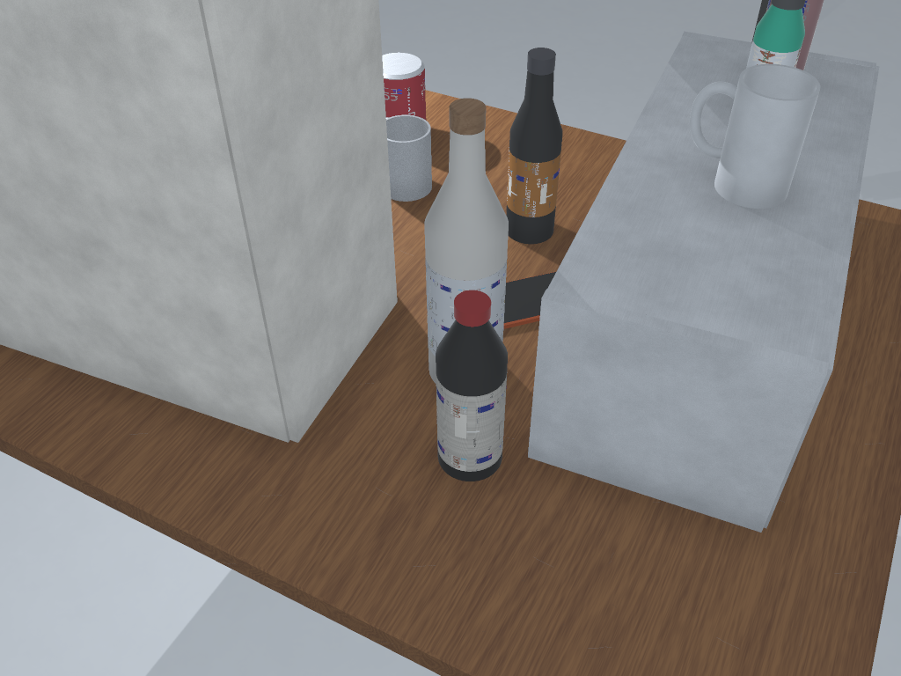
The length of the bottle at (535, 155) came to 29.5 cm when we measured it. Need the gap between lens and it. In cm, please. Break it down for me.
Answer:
Actual span = 29.5 cm, as given
Edges: (526, 243), (544, 48)
Span in the image = √((544 − 526)² + (243 − 48)²) = 196 px
Focal length ≈ 880 px
Depth = focal length × actual span / span in the image = 880 × 29.5 / 196 = 132.4 cm
